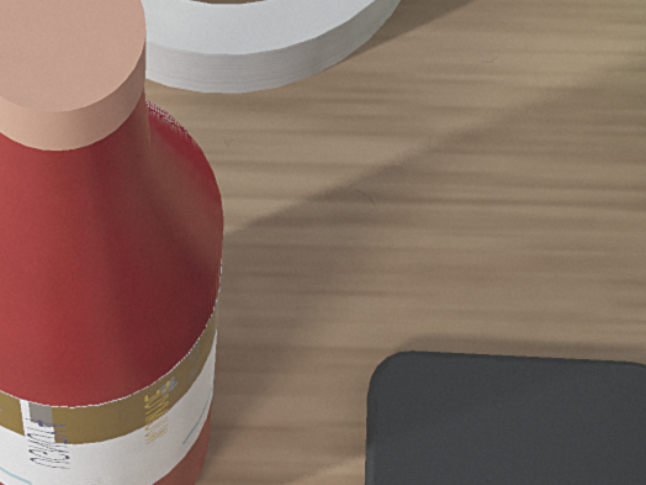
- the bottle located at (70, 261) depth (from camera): 53.9 cm.
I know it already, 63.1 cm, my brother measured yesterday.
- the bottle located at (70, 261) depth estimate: 63.1 cm.
